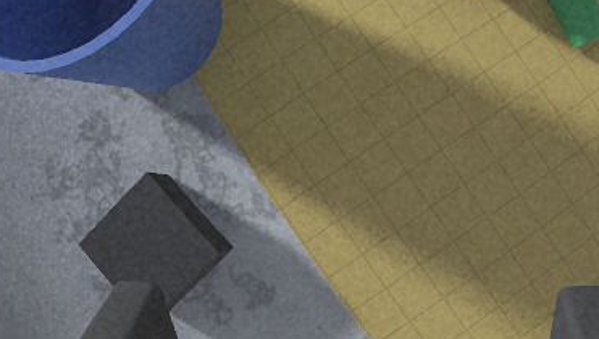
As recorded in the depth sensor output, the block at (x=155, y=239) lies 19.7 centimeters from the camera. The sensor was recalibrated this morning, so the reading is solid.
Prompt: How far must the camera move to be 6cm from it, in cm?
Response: 13.7cm

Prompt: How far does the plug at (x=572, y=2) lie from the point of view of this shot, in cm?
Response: about 20.1cm

